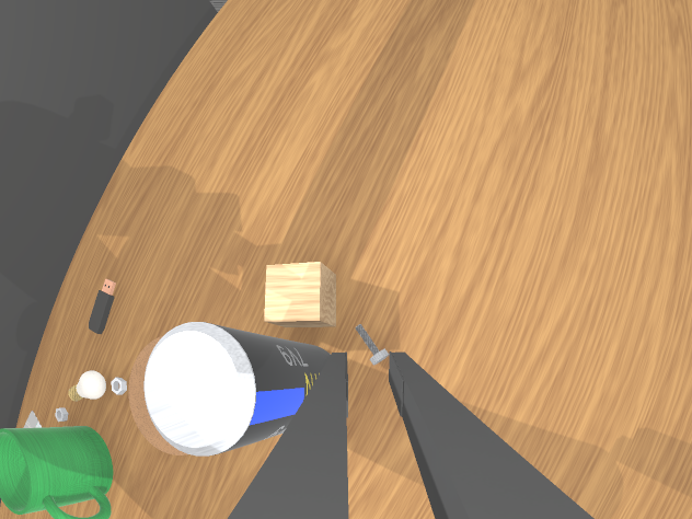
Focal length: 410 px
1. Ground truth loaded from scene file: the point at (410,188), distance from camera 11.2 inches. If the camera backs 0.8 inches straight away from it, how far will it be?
12 inches.
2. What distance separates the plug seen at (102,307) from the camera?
12.5 inches.
